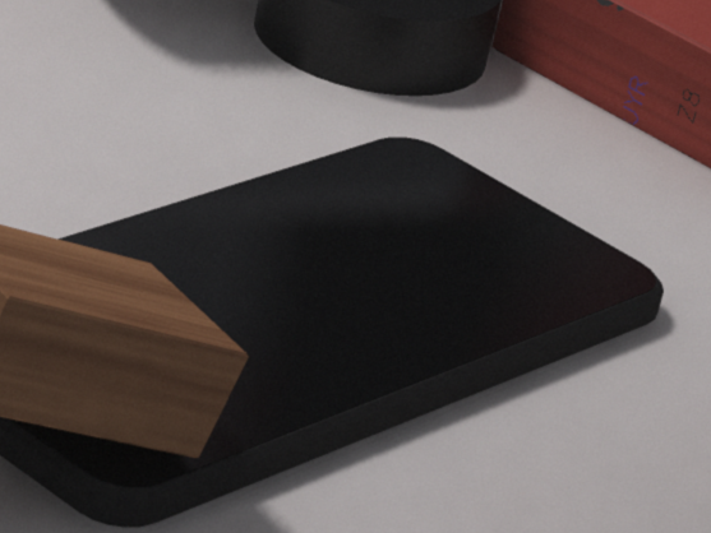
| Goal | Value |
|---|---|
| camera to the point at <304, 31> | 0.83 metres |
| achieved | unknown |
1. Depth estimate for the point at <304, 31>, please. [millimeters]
732 millimetres
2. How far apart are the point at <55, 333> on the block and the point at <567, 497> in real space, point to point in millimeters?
112 millimetres
